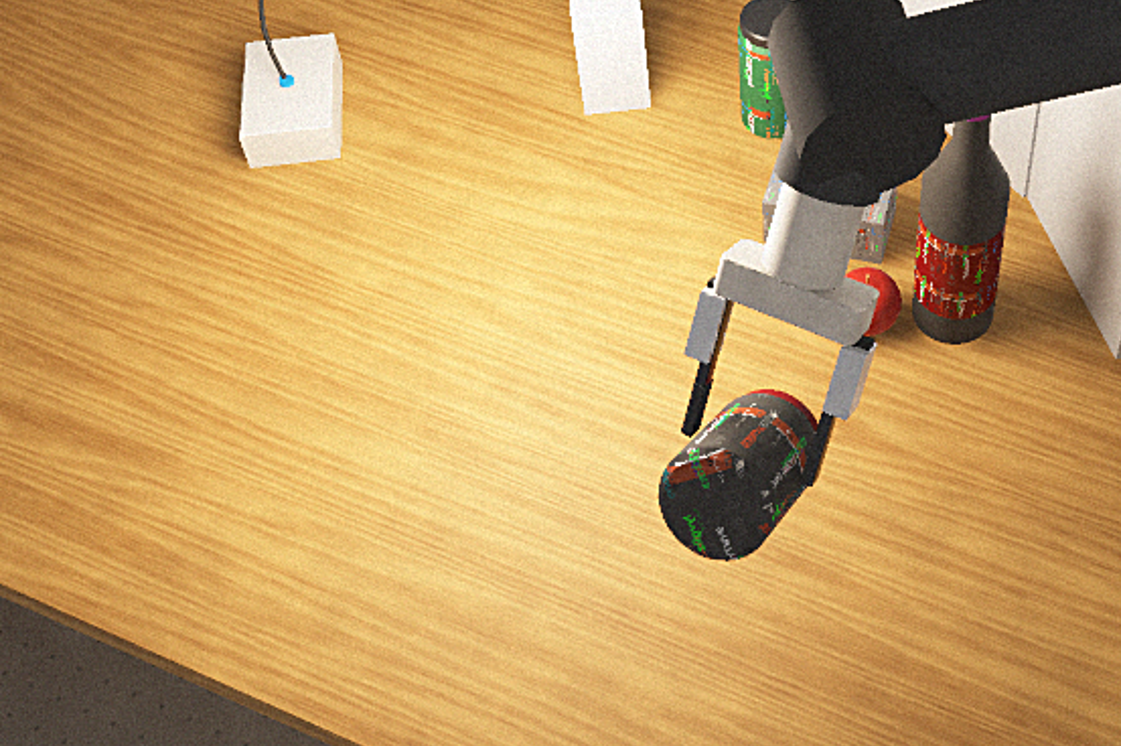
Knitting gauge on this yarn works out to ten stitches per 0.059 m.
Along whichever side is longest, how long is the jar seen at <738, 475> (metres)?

0.14 m

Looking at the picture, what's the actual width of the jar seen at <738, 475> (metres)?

0.08 m

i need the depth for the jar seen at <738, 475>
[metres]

1.24 m

